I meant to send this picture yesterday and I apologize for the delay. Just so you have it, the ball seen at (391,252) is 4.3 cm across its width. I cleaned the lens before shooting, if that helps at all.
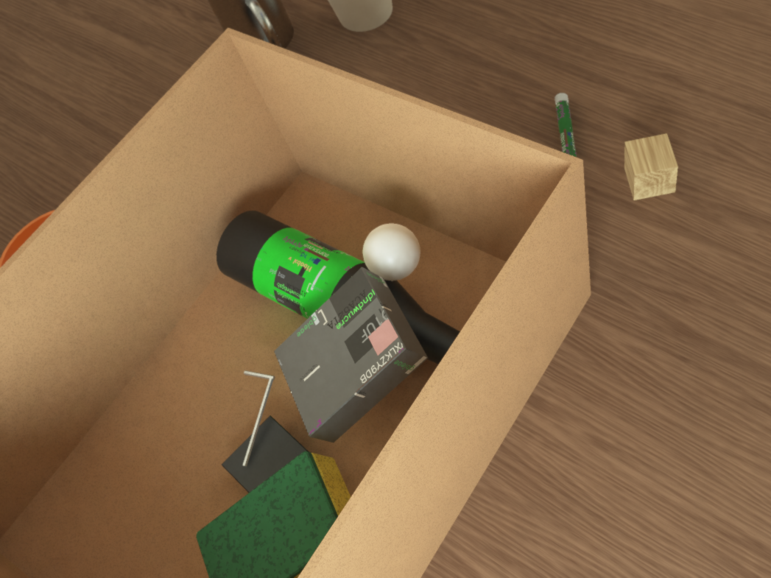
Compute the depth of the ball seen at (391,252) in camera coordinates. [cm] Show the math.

True size = 4.3 cm (your figure)
Endpoints: (367, 237), (416, 265)
Size in the image = sqrt((416 - 367)^2 + (265 - 237)^2) = 56 px
Focal length: about 820 px
Distance from the camera = focal length * true size / size in the image = 820 * 4.3 / 56 = 63.0 cm
